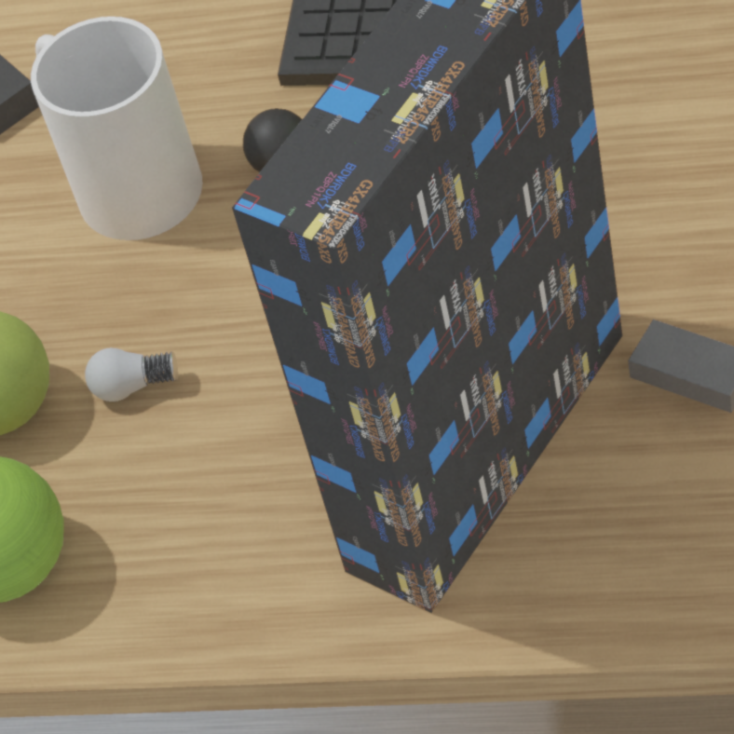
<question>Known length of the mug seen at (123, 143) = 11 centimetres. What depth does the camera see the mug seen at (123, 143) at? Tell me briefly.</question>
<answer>That's 115.7 centimetres.</answer>
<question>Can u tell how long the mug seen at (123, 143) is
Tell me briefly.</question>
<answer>It's 11 centimetres long.</answer>
